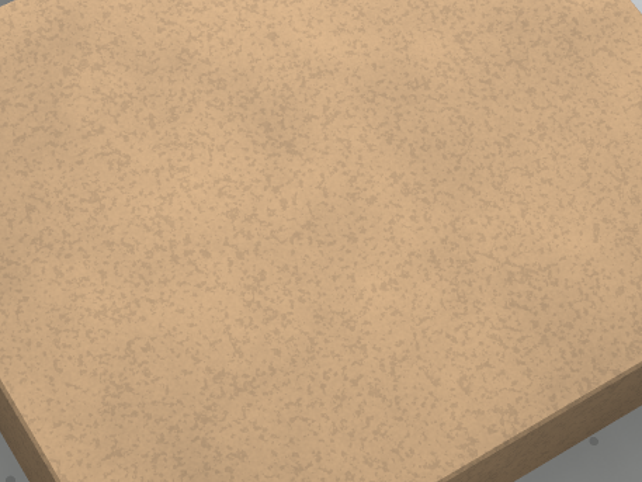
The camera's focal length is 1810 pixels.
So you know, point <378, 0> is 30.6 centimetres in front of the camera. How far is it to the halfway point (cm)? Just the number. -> 15.3
